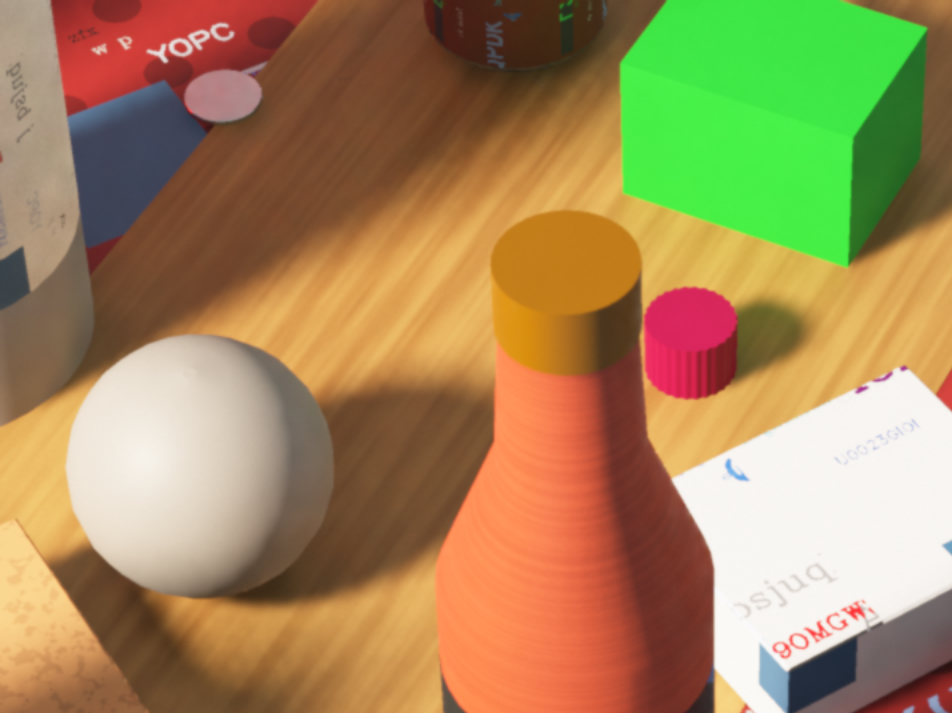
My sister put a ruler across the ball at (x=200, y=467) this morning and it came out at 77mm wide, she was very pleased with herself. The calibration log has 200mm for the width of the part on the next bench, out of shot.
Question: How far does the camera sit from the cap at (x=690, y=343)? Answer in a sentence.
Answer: The camera is 1336mm from the cap at (x=690, y=343).

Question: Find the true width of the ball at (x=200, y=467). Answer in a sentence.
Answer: It's 77mm.

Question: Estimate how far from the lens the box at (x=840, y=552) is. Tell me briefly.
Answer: Depth: 1260mm.

